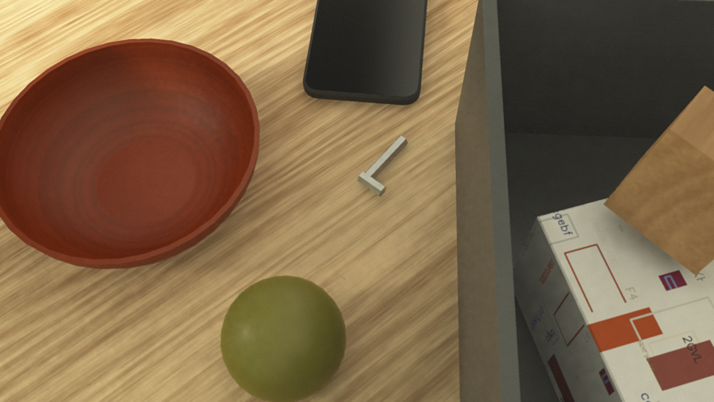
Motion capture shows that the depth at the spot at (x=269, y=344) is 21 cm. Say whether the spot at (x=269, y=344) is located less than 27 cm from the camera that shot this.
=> yes
